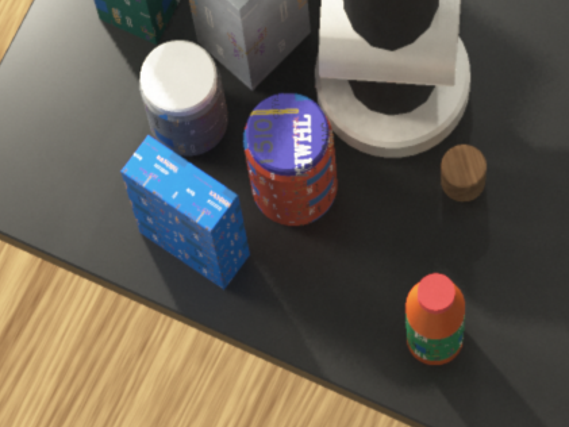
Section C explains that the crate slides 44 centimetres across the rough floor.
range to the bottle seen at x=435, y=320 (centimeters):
246
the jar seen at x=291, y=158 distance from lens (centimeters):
247
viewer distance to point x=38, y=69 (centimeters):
266
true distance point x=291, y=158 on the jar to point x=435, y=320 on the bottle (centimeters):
18
